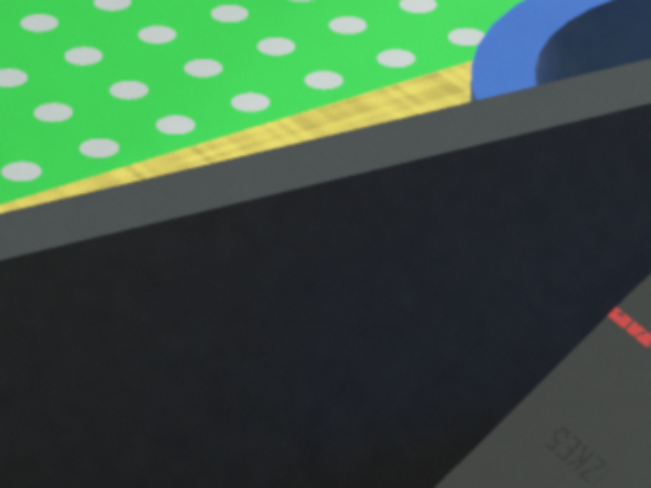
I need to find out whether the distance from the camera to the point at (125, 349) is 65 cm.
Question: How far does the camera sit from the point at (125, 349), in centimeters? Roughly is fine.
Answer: around 66 cm

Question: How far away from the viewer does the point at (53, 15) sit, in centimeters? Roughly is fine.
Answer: around 237 cm

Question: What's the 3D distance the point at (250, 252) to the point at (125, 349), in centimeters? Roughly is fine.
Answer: around 2 cm

